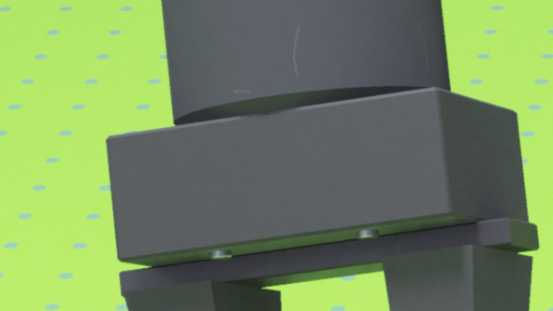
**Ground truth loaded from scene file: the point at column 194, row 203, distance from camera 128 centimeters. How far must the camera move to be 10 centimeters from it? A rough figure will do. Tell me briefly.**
That would be 118 centimeters.

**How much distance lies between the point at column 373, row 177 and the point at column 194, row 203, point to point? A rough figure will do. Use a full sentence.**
The direct distance between the point at column 373, row 177 and the point at column 194, row 203 works out to 5 centimeters.

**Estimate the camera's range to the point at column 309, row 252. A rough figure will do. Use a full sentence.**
Relative to the camera, the point at column 309, row 252 sits at a depth of 129 centimeters.

